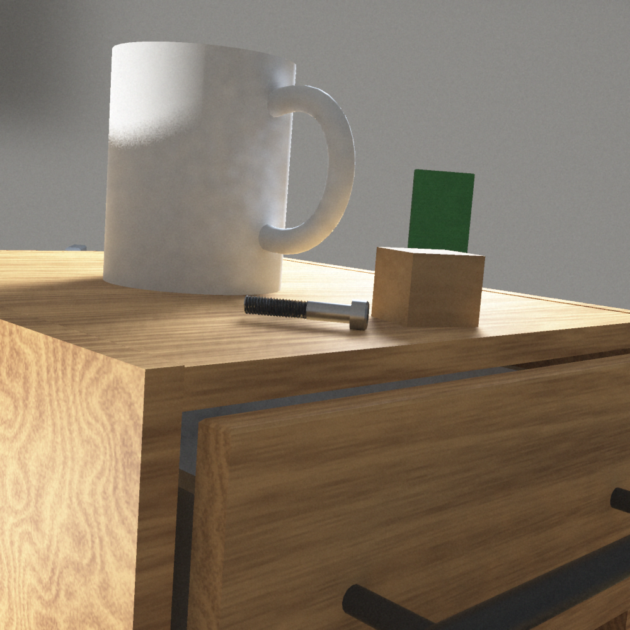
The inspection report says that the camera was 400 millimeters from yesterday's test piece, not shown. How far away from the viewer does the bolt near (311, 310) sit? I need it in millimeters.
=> 267
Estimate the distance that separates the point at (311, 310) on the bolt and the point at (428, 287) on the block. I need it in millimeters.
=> 42
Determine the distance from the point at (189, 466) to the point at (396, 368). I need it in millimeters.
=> 266
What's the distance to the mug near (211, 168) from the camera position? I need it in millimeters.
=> 323
